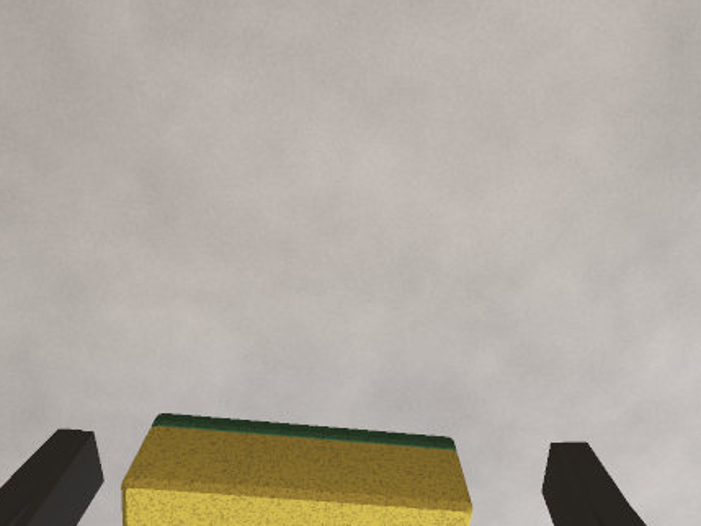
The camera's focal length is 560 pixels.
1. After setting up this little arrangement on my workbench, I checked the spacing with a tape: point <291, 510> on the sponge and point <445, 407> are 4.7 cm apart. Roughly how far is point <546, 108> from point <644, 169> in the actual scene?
2.7 cm
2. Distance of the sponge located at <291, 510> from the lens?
12.3 cm
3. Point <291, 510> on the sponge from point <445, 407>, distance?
4.7 cm
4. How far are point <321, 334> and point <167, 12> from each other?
7.7 cm
